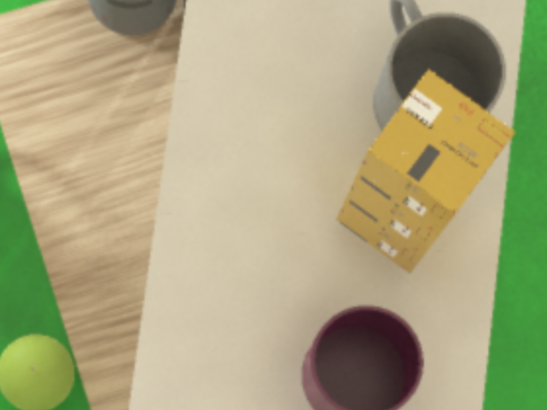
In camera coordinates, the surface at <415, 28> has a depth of 135 centimeters.
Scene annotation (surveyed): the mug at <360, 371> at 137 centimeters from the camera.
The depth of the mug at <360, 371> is 137 centimeters.
